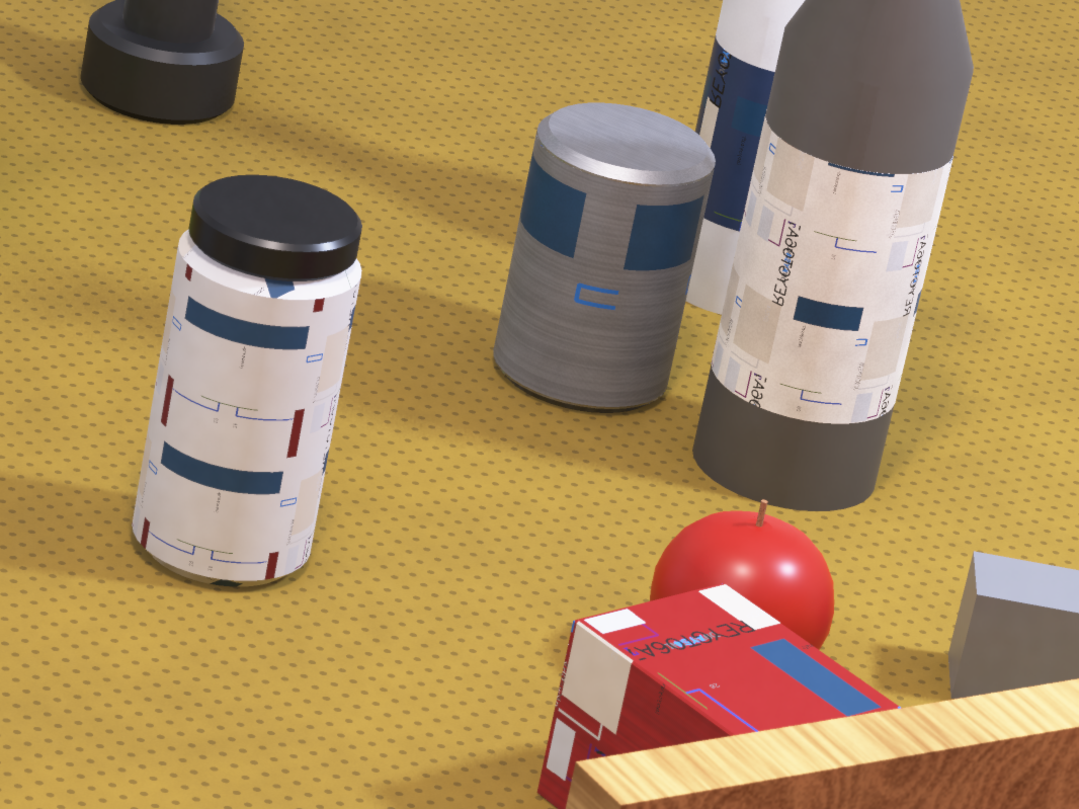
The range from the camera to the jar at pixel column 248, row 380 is 1.9 metres.
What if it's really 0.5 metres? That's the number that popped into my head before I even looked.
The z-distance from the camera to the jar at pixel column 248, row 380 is 1.9 metres.
